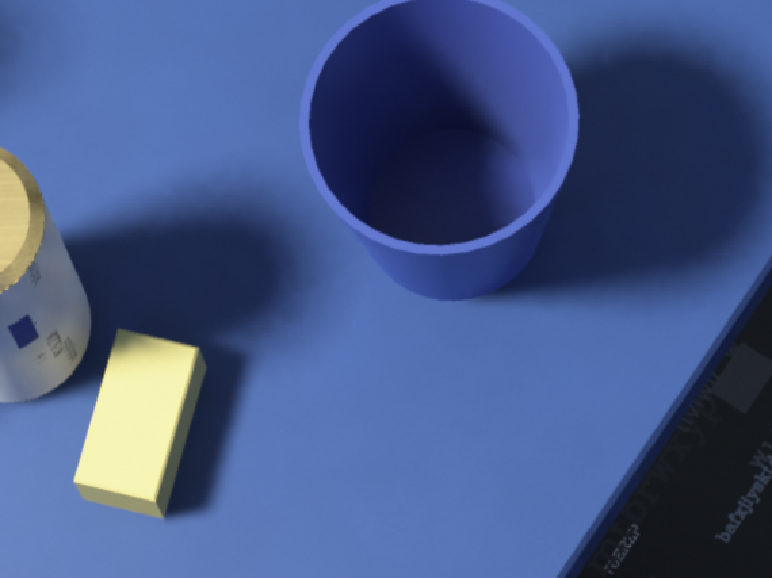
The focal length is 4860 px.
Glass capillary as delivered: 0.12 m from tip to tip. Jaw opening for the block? 0.03 m.
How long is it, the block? 0.06 m.
